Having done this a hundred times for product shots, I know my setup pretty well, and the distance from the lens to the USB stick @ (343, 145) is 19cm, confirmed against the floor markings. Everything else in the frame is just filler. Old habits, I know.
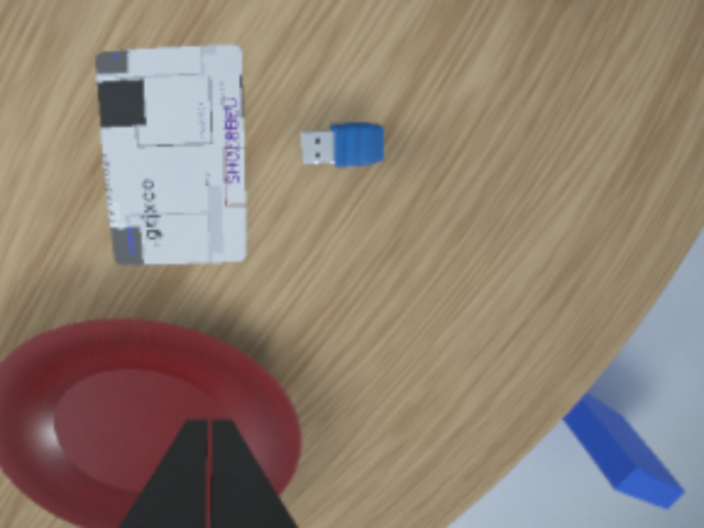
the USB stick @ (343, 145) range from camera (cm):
19
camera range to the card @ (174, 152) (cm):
18.3
